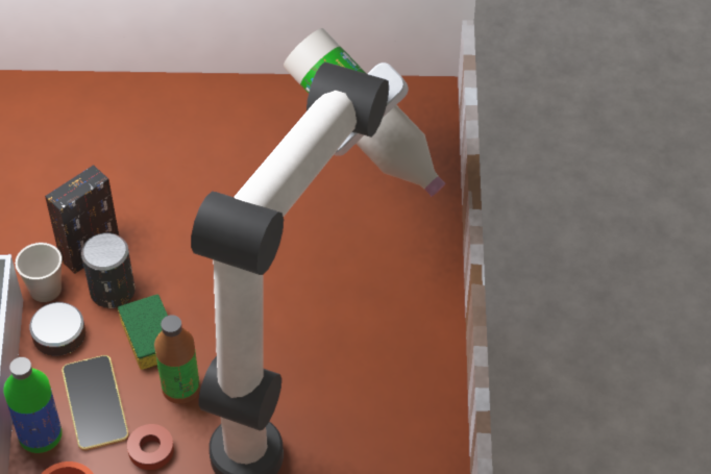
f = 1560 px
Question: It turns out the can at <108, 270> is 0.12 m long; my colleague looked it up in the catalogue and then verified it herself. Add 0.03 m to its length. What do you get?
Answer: 0.15 m

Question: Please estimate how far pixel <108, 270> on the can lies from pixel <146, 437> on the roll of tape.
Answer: roughly 0.26 m

